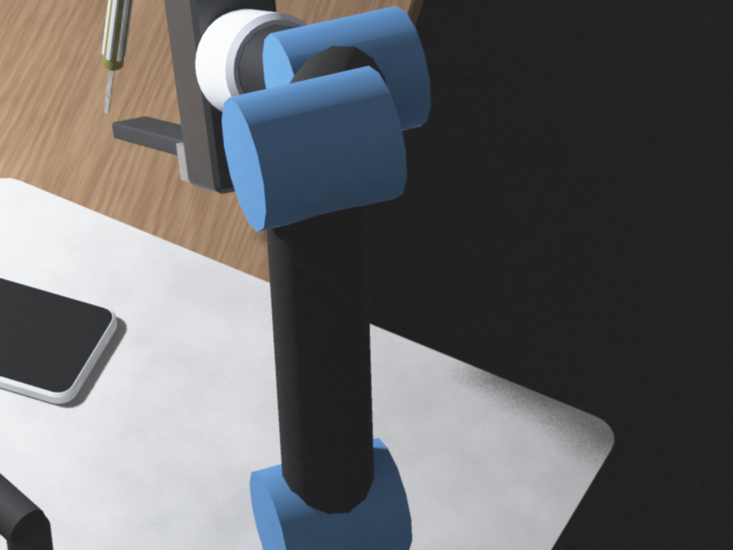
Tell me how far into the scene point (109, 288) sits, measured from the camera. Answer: 1.27 m
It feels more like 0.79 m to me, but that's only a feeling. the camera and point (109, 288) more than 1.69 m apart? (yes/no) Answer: no
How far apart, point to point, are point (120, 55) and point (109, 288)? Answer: 0.13 m
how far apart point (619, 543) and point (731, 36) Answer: 0.73 m
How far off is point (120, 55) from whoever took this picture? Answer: 1.24 m
